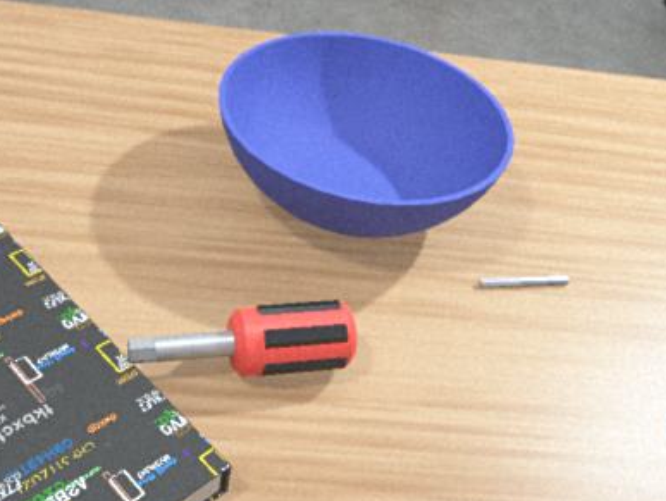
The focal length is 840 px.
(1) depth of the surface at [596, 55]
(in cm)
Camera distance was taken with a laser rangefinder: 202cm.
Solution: 202cm
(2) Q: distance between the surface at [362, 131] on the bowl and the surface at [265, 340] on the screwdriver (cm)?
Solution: around 17.8cm
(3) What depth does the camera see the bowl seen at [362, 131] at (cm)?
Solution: around 45.5cm
